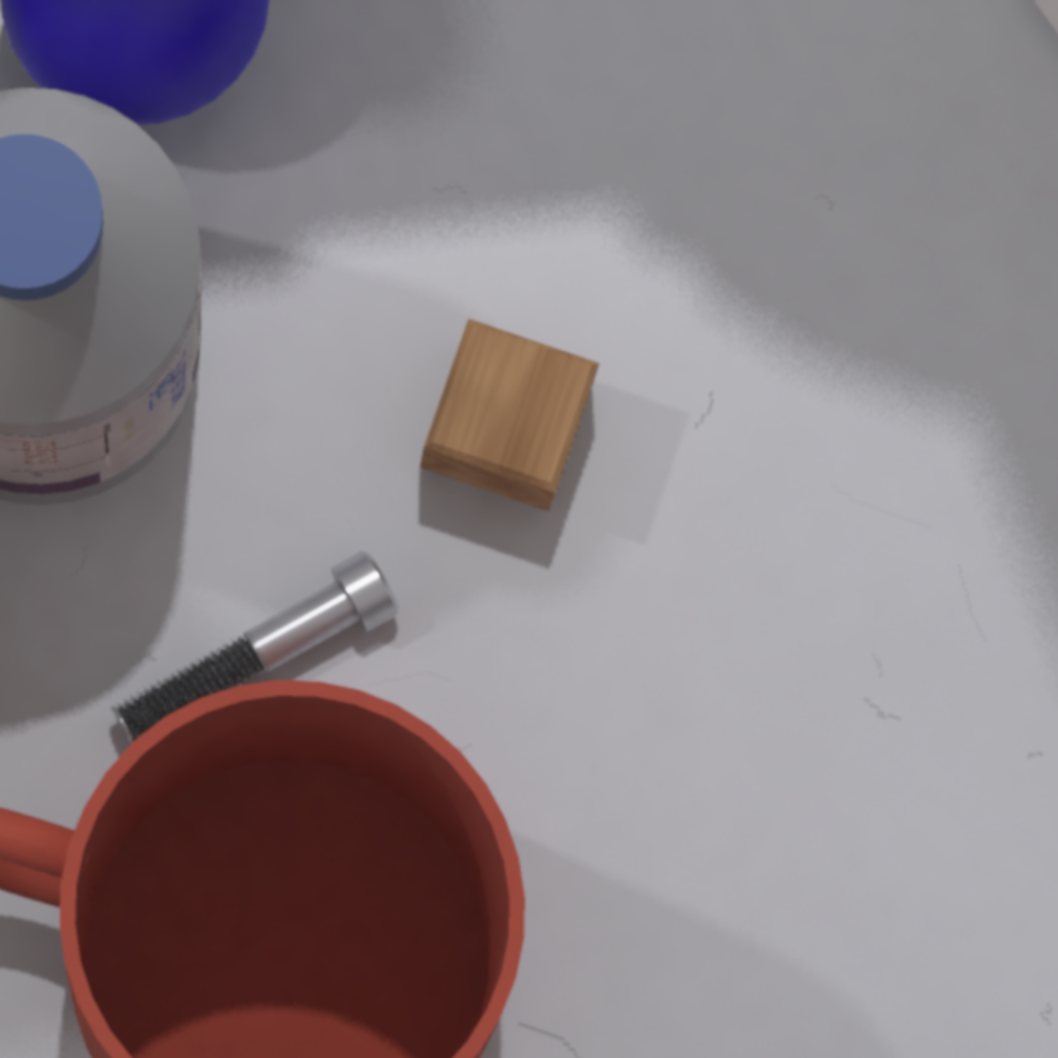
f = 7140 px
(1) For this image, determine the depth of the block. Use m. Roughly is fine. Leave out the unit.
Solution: 1.5
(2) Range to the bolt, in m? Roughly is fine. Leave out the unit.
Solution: 1.5
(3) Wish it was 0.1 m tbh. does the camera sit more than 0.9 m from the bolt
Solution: yes
